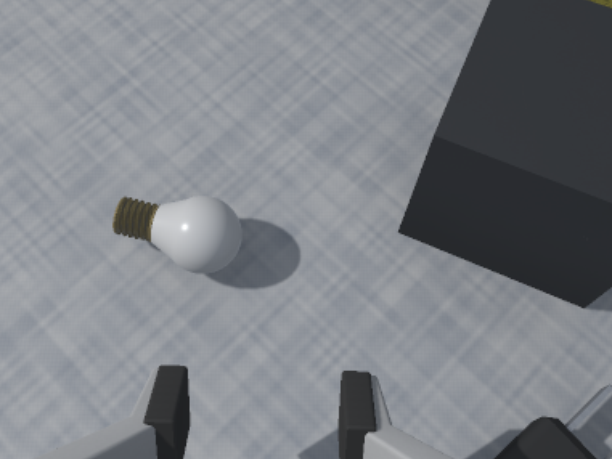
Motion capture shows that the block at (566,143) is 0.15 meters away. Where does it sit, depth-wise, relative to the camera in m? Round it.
0.15 meters
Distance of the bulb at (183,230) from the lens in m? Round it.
0.18 meters
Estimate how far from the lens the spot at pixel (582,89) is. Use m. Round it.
0.16 meters
